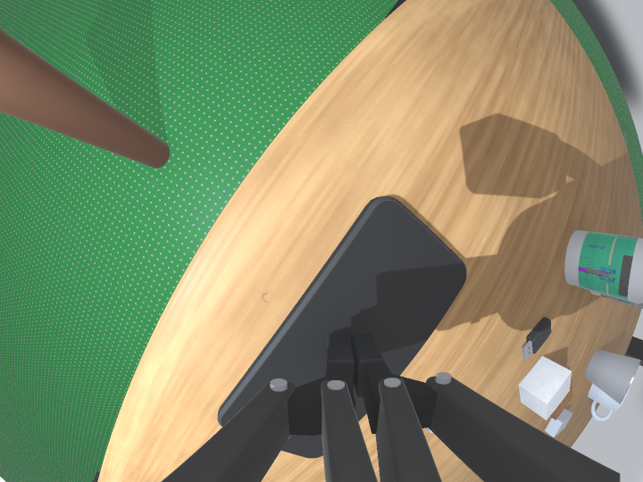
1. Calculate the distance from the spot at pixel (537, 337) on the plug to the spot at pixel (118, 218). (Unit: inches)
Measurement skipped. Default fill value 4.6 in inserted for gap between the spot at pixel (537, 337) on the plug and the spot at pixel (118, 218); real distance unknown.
around 40.2 in
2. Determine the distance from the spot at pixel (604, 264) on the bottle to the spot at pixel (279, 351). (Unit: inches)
around 9.4 in
